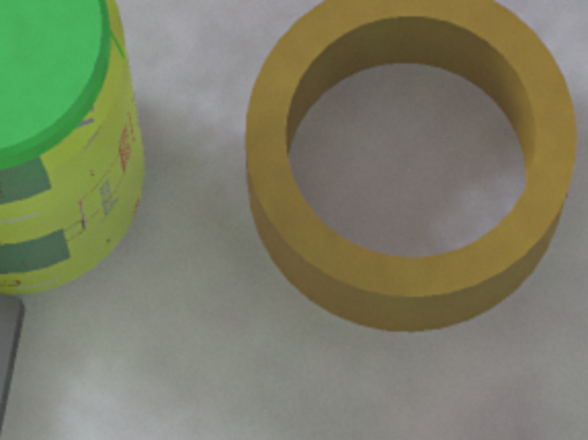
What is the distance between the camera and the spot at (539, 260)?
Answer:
about 1.035 m
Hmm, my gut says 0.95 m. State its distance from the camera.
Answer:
about 1.035 m
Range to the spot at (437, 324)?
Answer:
about 1.024 m
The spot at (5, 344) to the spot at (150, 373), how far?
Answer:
about 0.047 m
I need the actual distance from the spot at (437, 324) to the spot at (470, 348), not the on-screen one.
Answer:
about 0.014 m
